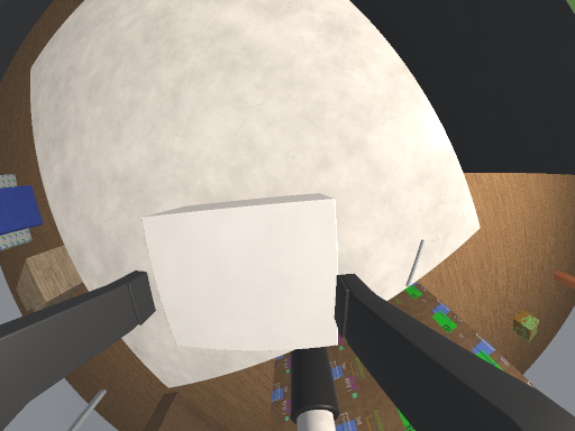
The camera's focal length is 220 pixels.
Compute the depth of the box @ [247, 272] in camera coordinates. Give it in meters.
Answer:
I'd say 0.166 m.
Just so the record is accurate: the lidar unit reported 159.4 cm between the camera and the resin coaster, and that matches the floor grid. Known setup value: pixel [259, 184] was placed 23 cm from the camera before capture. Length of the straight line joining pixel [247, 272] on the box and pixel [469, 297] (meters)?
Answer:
Straight line: 1.731 m.
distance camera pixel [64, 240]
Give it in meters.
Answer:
0.245 m.
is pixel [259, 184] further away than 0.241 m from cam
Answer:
No.
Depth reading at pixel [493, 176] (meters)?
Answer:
It's 1.011 m away.
